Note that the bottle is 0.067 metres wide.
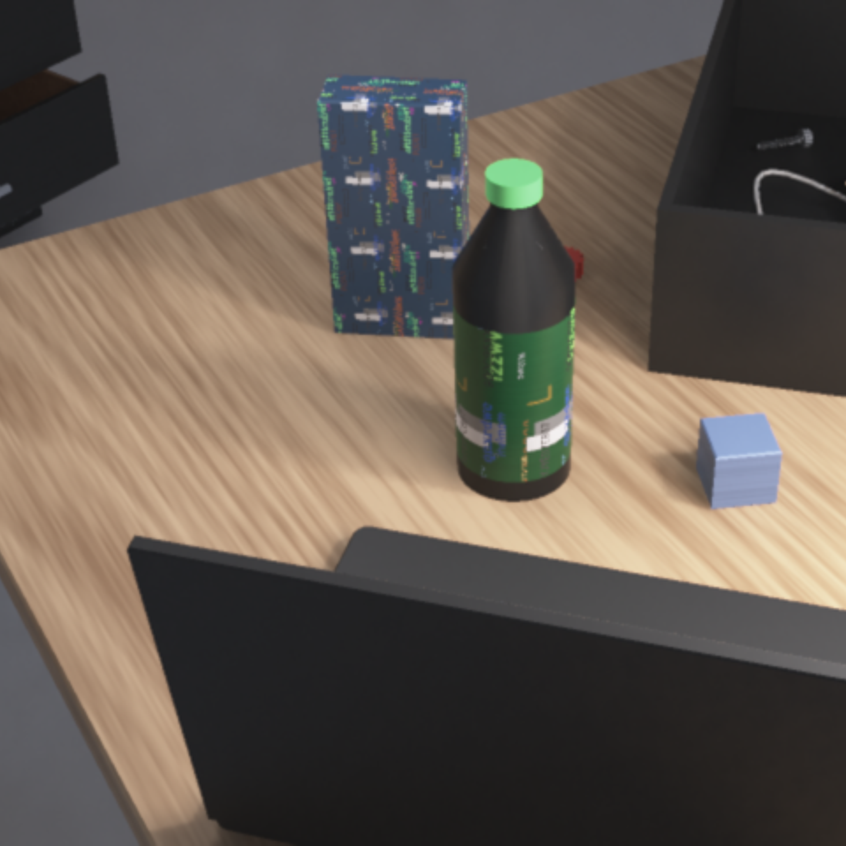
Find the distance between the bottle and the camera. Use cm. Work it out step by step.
Physical span ≈ 6.7 cm (from the question)
Edges: (453, 330), (573, 330)
Span in pixels = 573 - 453 = 120 px
Focal length ≈ 1750 px
Depth = focal length * physical span / span in pixels = 1750 * 6.7 / 120 = 97.7 cm
